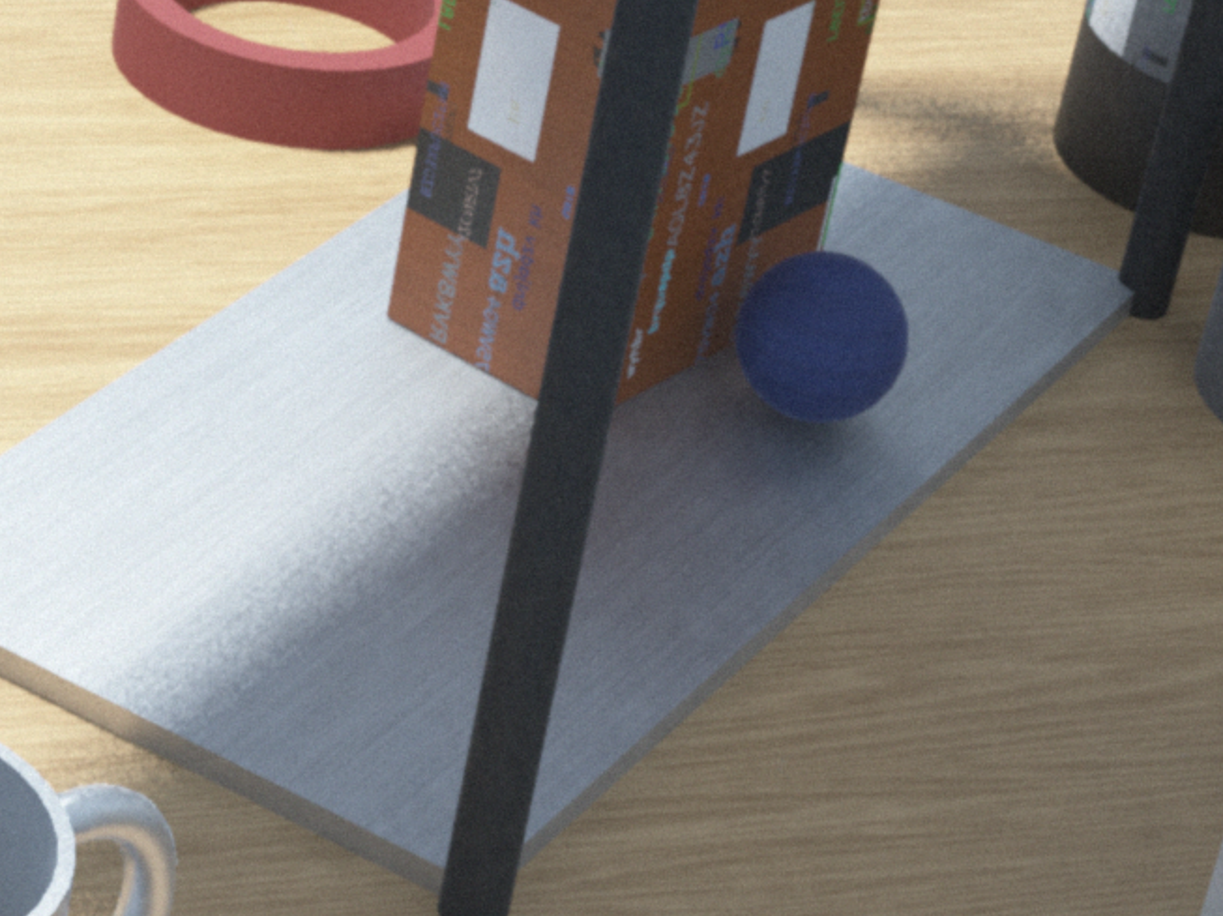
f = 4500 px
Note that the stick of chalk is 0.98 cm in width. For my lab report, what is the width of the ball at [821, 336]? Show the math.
Depth ≈ 107.4 cm
Edge pixels: (736, 337), (907, 337)
Apparent size = 907 − 736 = 171 px
True size = depth × apparent size ÷ focal length = 107.4 × 171 ÷ 4500 = 4.1 cm
